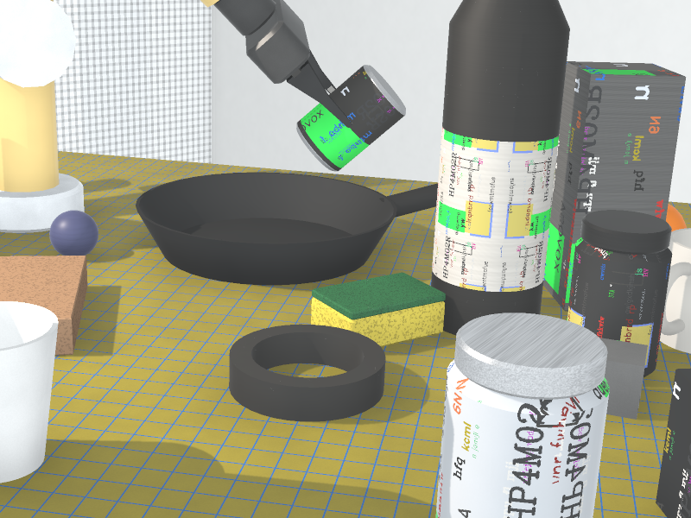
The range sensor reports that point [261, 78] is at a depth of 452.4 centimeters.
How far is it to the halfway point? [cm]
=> 226.2 cm
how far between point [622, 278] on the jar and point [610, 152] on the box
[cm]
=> 15.6 cm
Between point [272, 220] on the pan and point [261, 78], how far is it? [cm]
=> 351.9 cm
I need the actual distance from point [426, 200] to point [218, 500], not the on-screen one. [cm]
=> 51 cm
